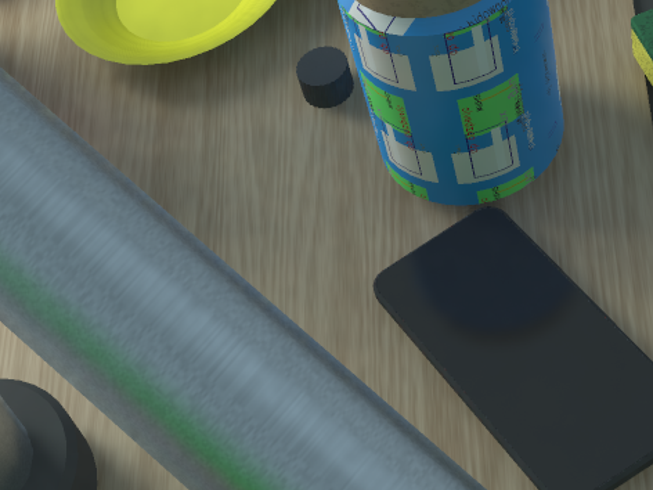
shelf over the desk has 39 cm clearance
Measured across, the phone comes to 7 cm.
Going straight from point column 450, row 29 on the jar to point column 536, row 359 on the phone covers 15 cm.
